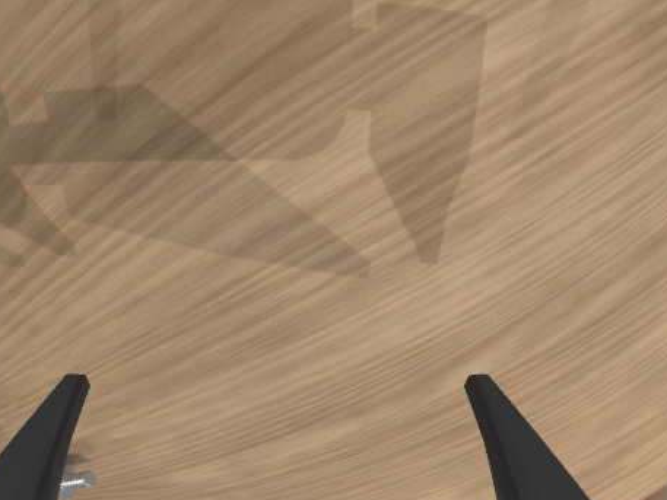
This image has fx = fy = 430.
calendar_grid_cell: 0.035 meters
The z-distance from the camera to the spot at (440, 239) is 0.11 meters.
